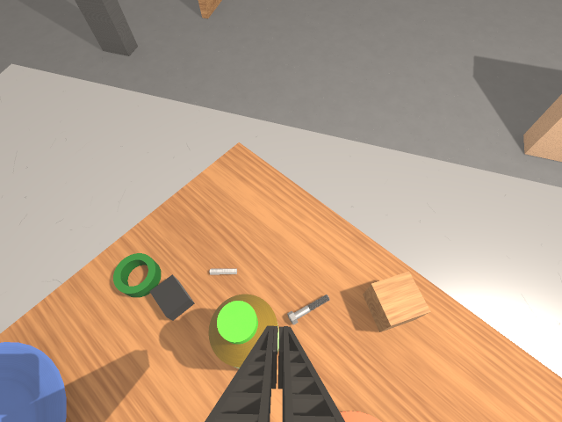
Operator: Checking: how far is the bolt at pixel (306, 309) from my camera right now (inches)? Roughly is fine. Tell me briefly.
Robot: 14 inches.
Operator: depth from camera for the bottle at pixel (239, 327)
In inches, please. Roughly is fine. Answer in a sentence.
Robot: It's 9 inches away.
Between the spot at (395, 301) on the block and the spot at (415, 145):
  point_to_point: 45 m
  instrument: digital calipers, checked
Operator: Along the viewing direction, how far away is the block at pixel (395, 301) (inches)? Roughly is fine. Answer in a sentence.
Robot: I'd estimate 13 inches.
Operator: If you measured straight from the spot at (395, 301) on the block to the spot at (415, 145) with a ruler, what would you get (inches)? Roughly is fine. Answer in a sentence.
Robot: Roughly 45 inches. The 45 m figure must have the wrong number or unit.
